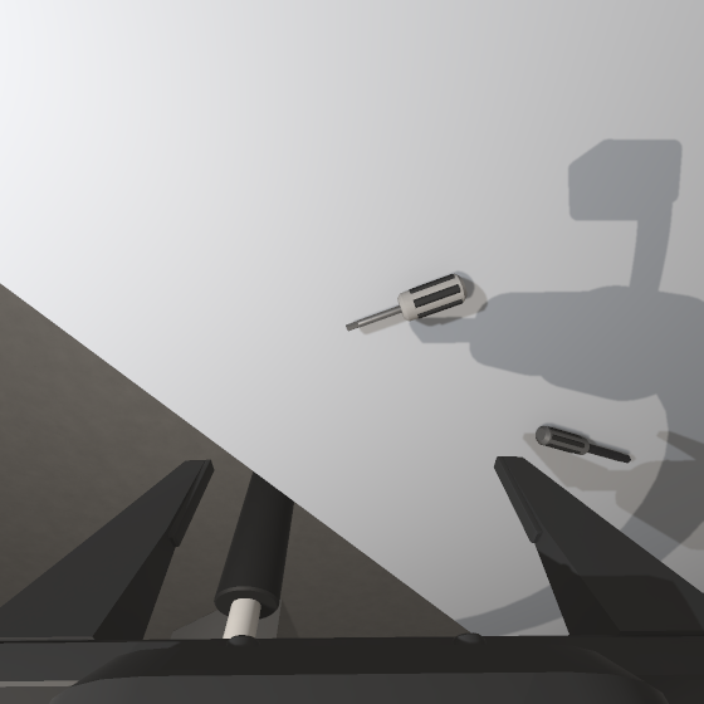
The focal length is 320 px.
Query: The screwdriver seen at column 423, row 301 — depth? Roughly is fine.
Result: approximately 23 cm
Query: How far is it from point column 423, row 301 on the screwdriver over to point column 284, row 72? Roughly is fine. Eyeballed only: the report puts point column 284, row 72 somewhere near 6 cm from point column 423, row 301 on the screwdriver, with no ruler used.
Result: approximately 16 cm
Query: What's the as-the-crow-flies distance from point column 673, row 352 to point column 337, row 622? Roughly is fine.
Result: approximately 223 cm
